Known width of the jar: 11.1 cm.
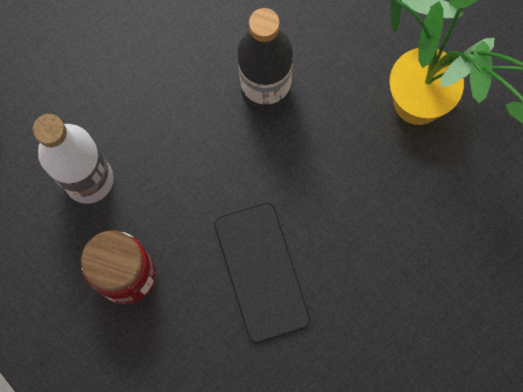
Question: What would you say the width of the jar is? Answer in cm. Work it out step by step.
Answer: Actual size ~ 11.1 cm (as stated)
There's nothing to calculate: the width is 11.1 cm.
